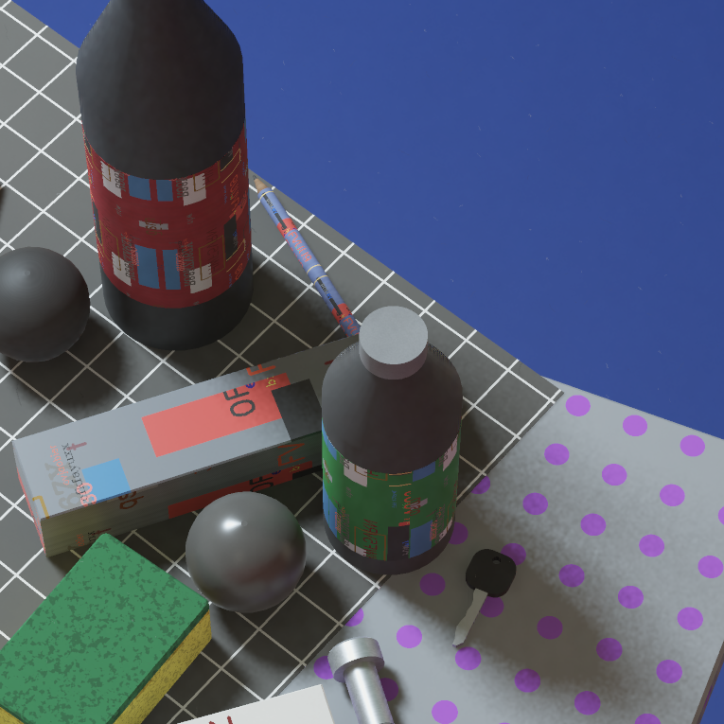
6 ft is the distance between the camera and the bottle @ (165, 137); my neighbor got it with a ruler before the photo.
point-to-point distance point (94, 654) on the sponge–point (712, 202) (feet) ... 5
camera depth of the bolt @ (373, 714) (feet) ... 6
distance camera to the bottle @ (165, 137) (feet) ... 6
